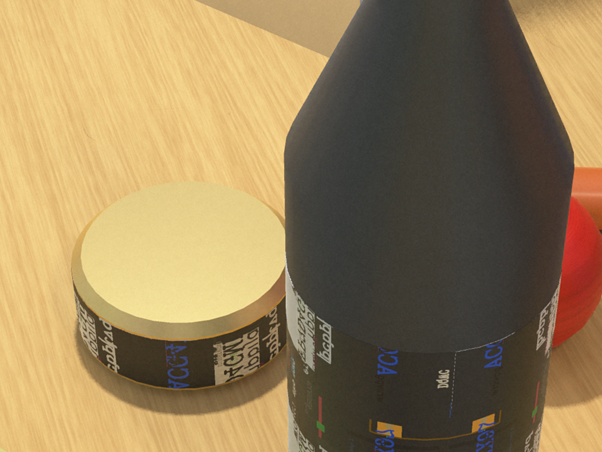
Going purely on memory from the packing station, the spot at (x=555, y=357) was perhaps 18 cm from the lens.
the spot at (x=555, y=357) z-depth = 67 cm.
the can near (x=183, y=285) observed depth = 65 cm.
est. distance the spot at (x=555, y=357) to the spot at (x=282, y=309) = 11 cm.
